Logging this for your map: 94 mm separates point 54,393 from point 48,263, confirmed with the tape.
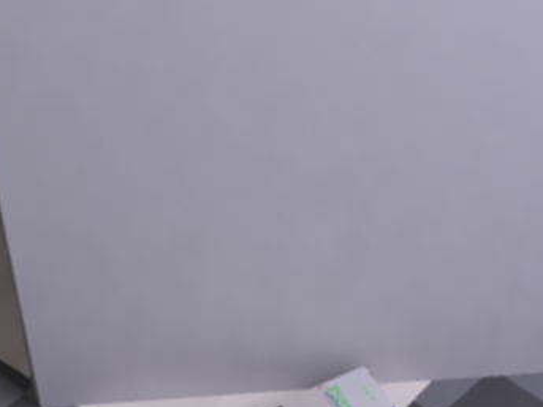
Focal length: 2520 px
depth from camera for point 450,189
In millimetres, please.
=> 1163
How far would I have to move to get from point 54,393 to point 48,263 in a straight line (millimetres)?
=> 94
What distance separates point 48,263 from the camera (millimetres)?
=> 1189
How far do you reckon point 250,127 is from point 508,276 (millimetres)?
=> 160
